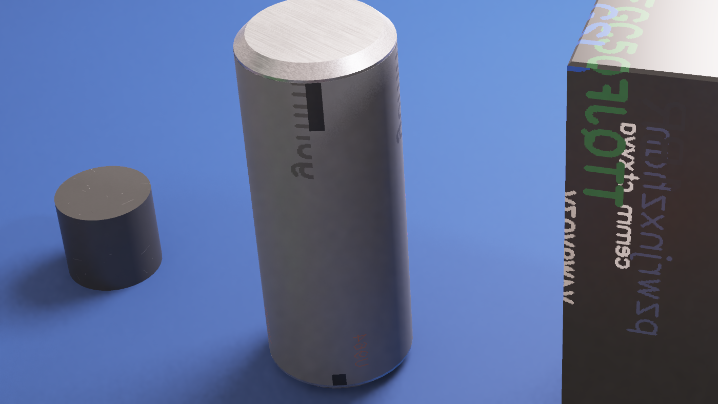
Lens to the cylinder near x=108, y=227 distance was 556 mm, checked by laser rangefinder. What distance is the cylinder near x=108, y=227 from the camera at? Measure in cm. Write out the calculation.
Depth ≈ 55.6 cm (given)
There's nothing to calculate: the depth is 55.6 cm.
